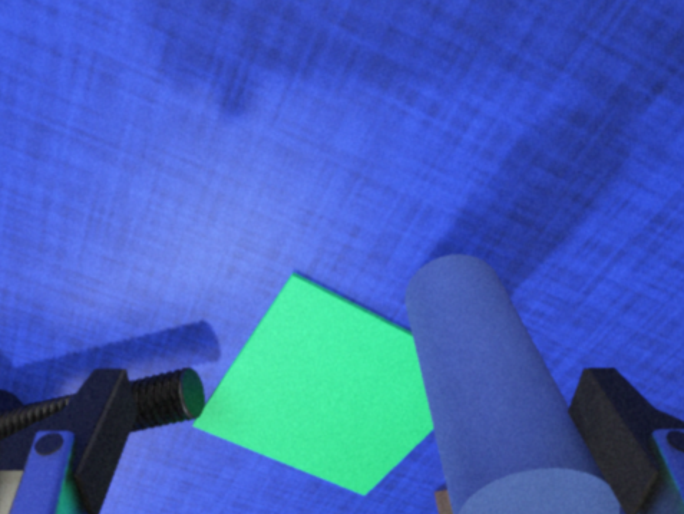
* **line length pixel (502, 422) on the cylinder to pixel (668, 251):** 110 millimetres
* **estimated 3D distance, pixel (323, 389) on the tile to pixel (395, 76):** 124 millimetres
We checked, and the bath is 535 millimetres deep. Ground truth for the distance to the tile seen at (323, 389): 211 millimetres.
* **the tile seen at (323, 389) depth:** 211 millimetres
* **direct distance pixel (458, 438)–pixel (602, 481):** 30 millimetres
